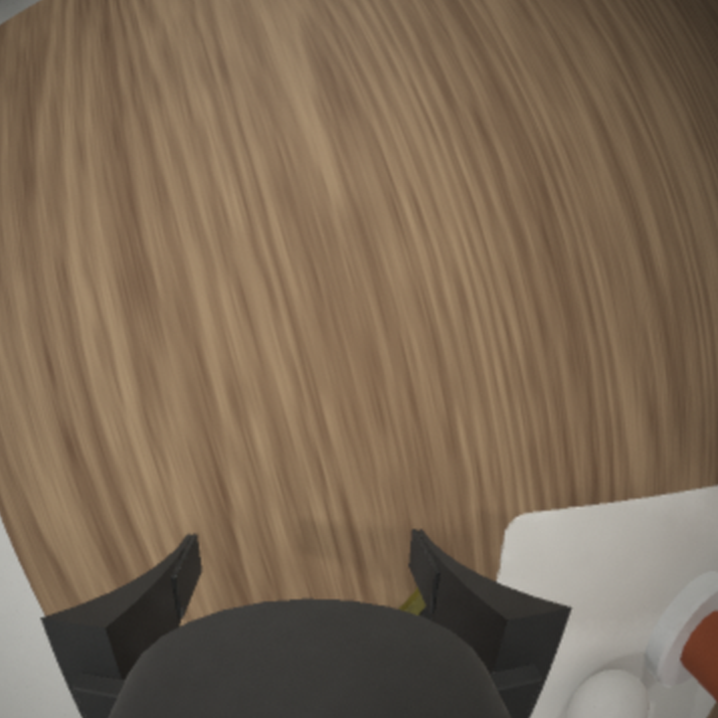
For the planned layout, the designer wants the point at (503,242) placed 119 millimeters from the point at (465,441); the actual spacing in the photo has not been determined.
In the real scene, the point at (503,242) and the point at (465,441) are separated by 93 millimeters, point to point.
